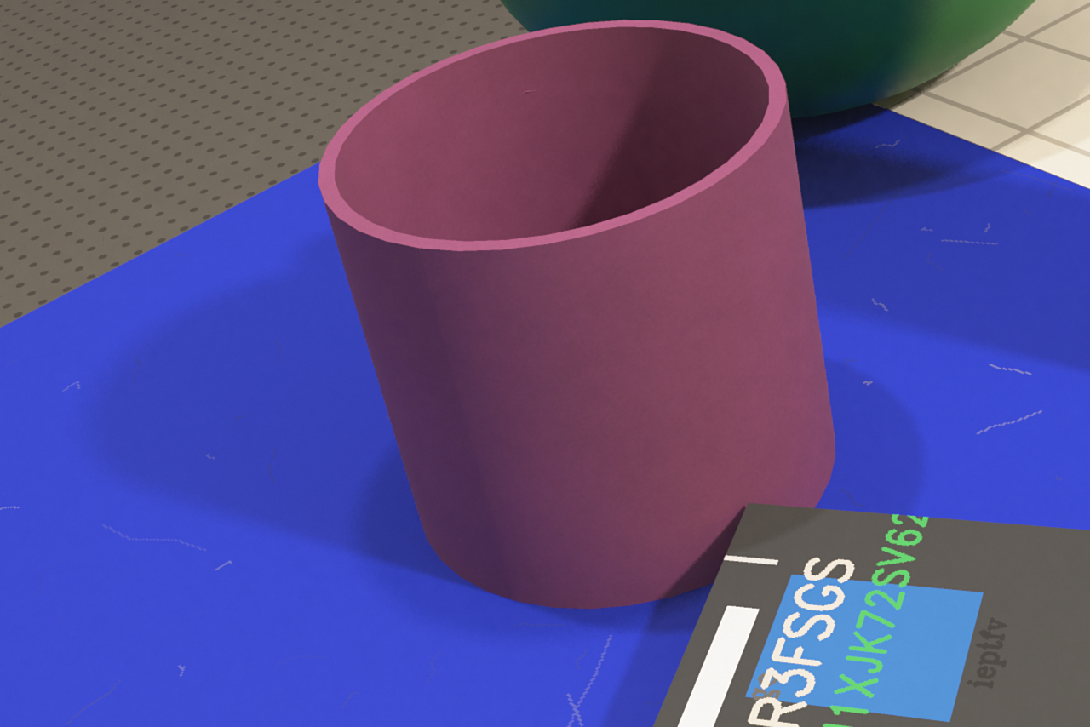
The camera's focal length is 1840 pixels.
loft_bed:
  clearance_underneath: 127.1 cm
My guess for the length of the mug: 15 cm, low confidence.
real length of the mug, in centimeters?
11.5 cm
